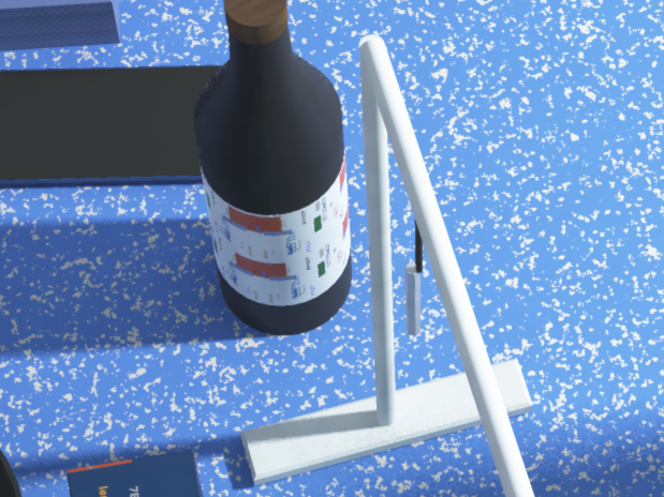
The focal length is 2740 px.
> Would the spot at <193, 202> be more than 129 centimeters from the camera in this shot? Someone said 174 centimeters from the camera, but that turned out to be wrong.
yes
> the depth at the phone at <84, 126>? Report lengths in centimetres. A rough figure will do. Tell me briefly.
It's roughly 161 centimeters from the lens.
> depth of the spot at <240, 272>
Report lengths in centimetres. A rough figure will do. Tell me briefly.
149 centimeters or so.
